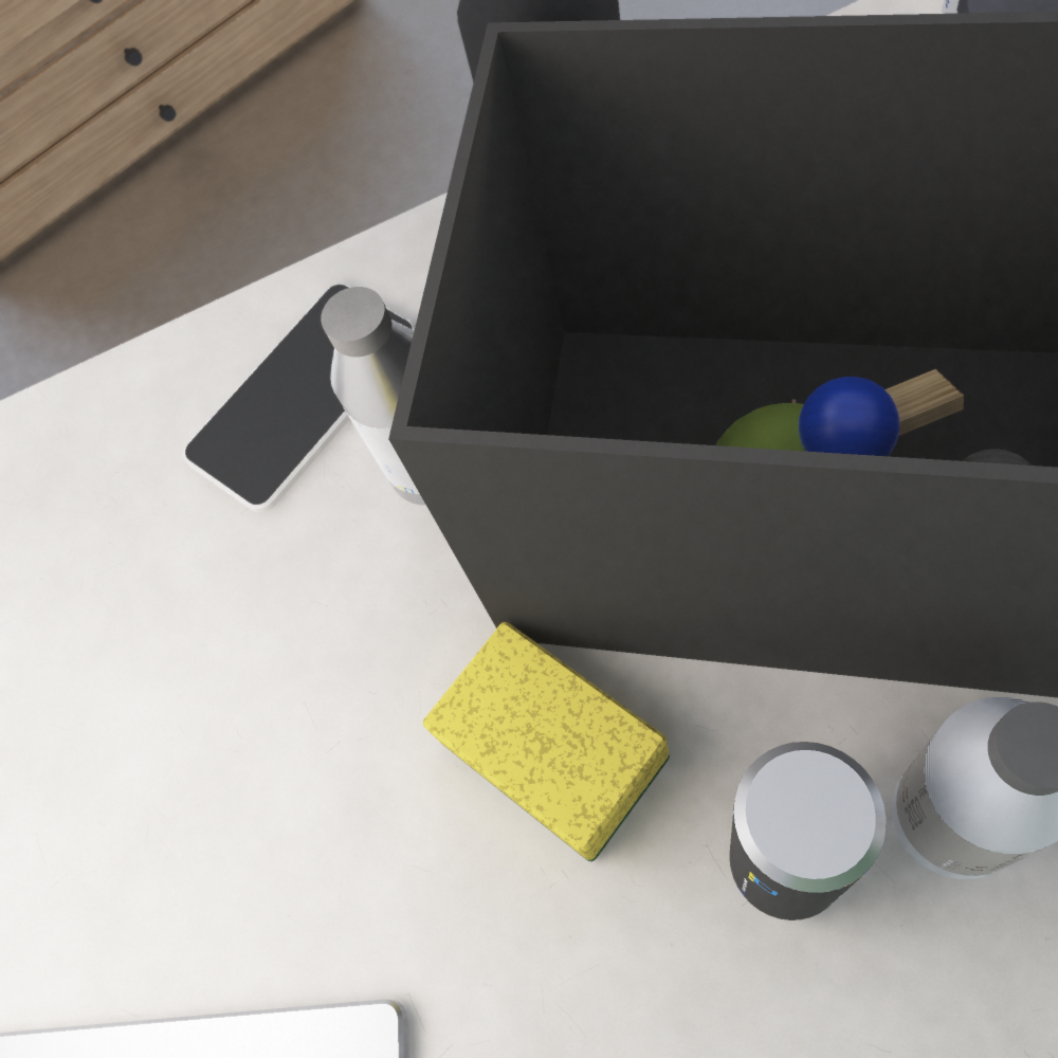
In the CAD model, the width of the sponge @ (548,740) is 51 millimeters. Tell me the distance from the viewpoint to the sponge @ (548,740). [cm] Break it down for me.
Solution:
Real span ≈ 5.1 cm (given)
Opposite edges: (506, 793), (592, 684)
Span in the image = √((592 - 506)² + (793 - 684)²) = 139 px
Focal length ≈ 1060 px
Distance from the camera = focal length · real span / span in the image = 1060 · 5.1 / 139 = 38.9 cm
